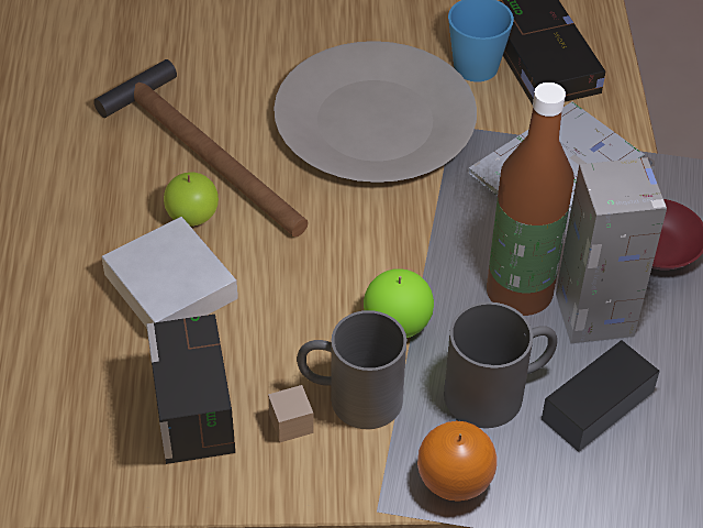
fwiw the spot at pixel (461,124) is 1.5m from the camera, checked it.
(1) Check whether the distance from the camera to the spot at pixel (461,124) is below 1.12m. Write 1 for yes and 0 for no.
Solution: 0
